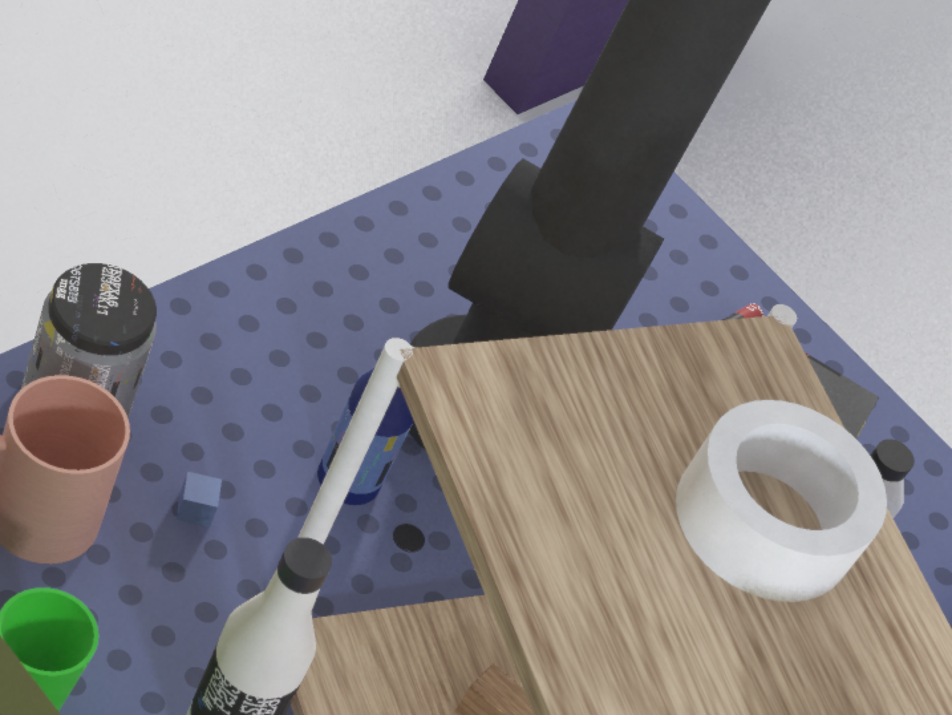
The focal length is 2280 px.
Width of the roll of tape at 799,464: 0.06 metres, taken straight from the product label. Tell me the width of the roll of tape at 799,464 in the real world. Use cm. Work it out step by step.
Actual size = 6.0 cm (as stated)
So the width is 6.0 cm.
